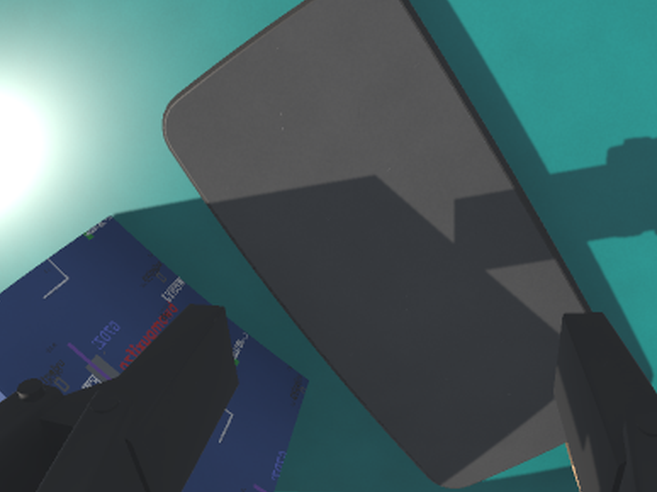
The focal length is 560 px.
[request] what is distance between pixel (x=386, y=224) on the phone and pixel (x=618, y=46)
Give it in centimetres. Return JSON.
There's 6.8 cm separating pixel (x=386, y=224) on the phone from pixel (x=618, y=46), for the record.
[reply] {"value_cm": 6.8}
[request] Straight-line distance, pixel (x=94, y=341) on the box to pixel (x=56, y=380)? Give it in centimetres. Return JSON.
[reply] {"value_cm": 1.5}
